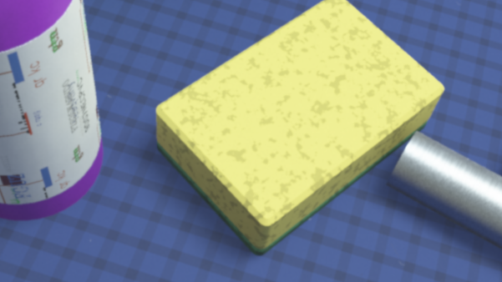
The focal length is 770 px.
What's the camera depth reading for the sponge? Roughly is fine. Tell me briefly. Maybe 31 cm.
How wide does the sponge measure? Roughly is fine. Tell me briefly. Just about 7 cm.
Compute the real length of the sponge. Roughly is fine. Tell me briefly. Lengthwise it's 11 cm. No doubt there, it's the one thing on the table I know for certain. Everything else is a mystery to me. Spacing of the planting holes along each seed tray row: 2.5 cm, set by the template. 11 cm end to end.
